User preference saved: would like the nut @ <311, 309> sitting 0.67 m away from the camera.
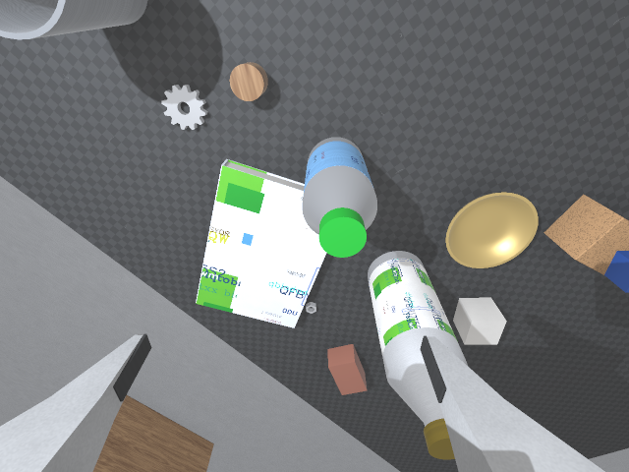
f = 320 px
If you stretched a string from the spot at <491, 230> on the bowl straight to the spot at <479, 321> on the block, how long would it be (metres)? 0.107 meters
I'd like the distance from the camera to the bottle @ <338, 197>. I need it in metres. 0.214 meters
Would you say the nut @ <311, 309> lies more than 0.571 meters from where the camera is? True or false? false
